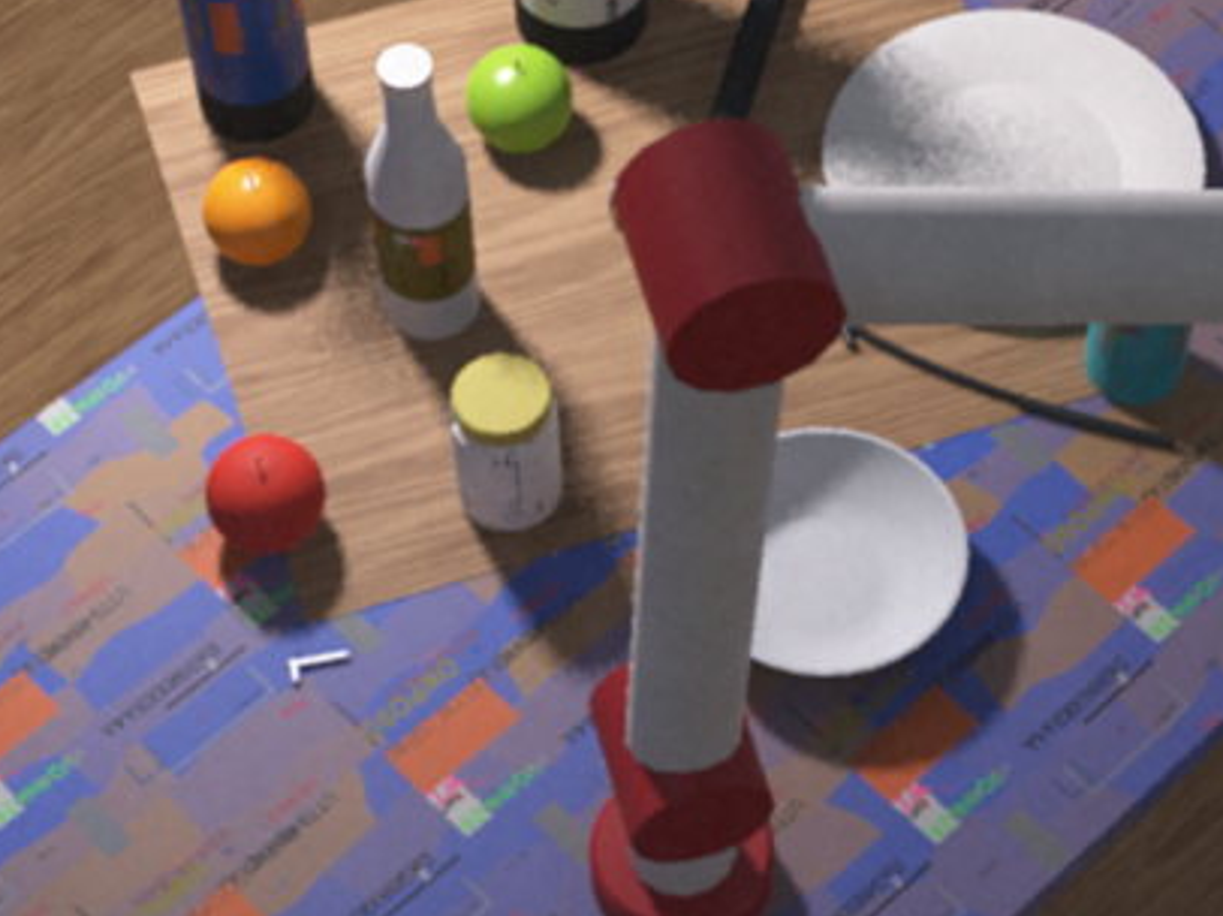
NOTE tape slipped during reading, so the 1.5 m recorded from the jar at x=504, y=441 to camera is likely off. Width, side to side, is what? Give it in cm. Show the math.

Distance ≈ 196.2 cm
Endpoints: (452, 448), (557, 437)
Size in pixels = √((557 − 452)² + (448 − 437)²) = 106 px
Focal length ≈ 3390 px
Actual size = distance × size in pixels / focal length = 196.2 × 106 / 3390 = 6.1 cm
